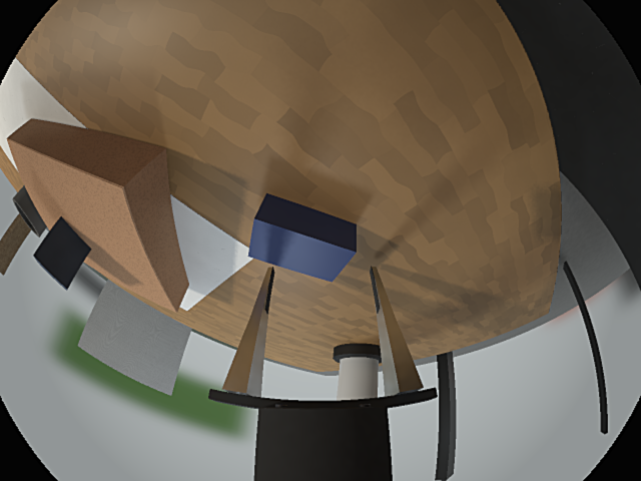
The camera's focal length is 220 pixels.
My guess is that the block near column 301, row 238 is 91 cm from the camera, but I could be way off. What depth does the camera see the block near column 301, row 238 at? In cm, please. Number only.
11.6
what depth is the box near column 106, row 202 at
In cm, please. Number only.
8.4
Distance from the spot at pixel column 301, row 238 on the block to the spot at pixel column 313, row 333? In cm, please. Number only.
22.3
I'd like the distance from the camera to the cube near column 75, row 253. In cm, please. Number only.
11.6
